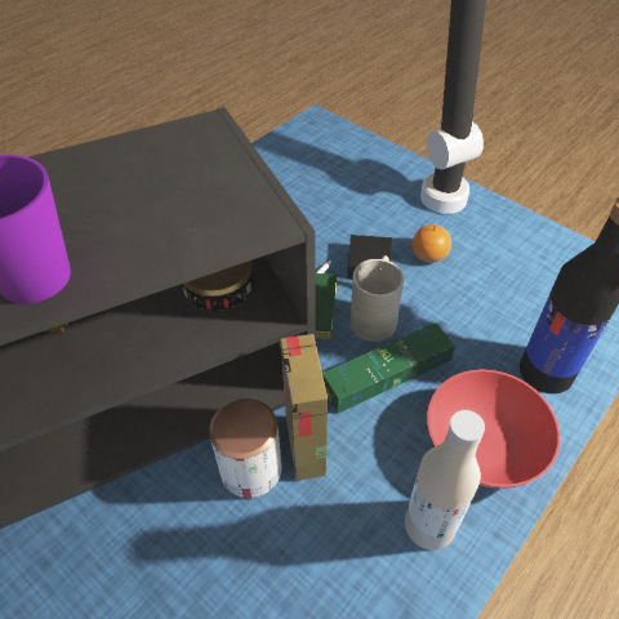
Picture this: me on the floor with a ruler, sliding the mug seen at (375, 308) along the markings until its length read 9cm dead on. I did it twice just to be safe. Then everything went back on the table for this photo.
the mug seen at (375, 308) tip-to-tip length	9cm
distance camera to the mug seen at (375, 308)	64cm
